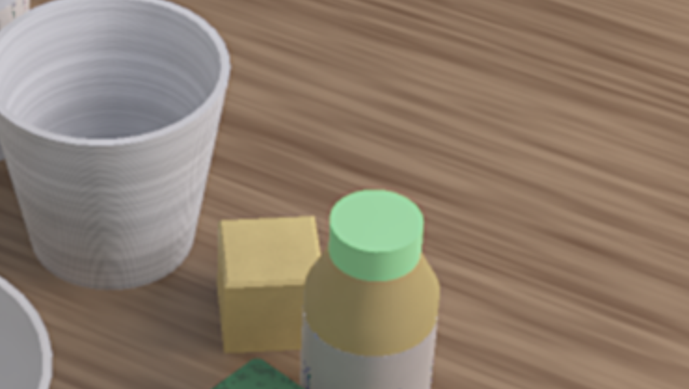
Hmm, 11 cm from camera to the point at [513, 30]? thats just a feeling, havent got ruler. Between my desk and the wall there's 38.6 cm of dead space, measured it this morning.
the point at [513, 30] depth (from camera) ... 93.1 cm.
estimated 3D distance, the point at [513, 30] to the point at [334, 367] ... 27.4 cm.
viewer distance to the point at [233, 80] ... 89.6 cm.
